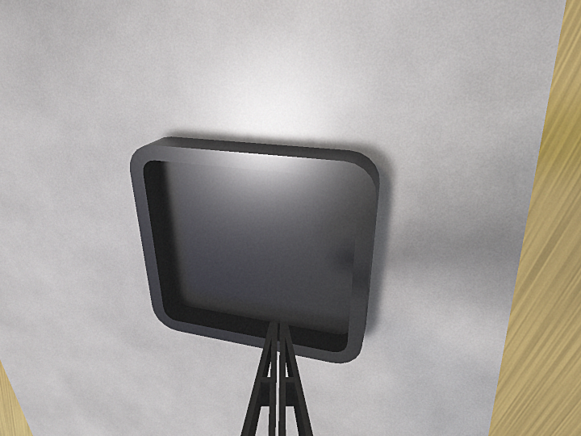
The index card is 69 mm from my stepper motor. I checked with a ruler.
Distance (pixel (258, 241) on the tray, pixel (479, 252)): 98 mm.
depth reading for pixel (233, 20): 166 mm.
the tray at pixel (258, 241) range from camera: 201 mm.
